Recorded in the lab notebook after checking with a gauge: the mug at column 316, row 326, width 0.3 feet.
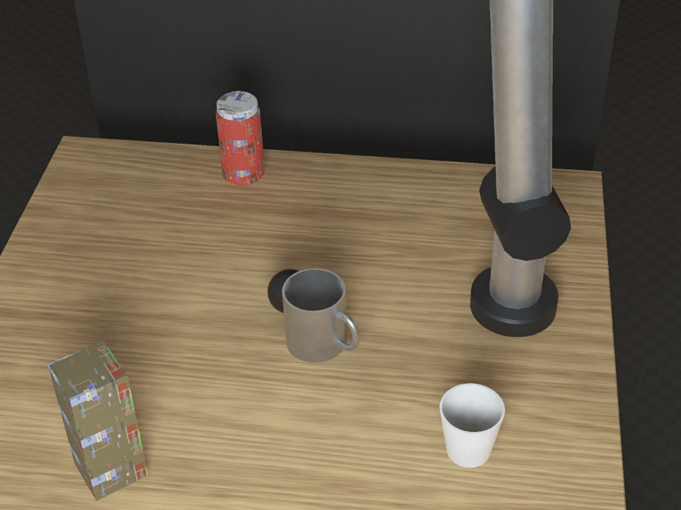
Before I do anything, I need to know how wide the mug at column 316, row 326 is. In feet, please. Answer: 0.3 feet.
